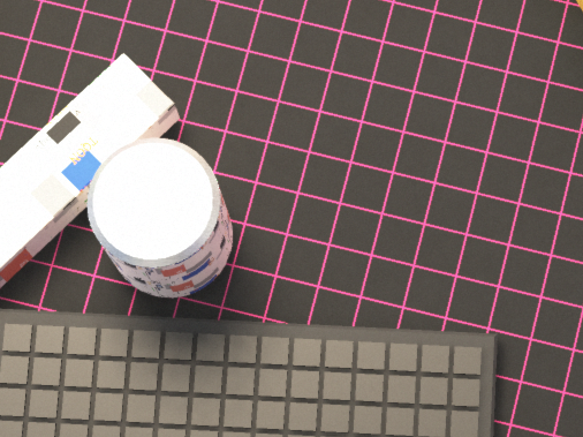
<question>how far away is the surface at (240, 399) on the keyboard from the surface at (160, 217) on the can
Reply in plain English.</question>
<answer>~0.14 m</answer>
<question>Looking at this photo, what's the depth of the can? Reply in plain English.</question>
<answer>Somewhere near 1.21 m.</answer>
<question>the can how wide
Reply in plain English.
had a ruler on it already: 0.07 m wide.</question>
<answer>0.07 m wide.</answer>
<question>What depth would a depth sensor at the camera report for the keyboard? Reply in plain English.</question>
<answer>1.24 m from the camera.</answer>
